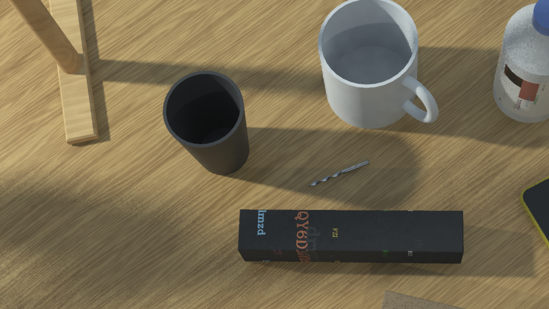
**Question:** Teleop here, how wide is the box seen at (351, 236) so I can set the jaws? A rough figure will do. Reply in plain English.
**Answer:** The width of the box seen at (351, 236) is 2 in.

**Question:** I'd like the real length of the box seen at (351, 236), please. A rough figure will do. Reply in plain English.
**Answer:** Along its longest axis, the box seen at (351, 236) measures 8 in.

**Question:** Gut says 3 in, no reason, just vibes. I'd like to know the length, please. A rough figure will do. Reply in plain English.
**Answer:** The span of the box seen at (351, 236) along its longest direction is 8 in.

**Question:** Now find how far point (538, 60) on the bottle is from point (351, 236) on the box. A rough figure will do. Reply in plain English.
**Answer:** The distance from point (351, 236) on the box to point (538, 60) on the bottle is 9 in.

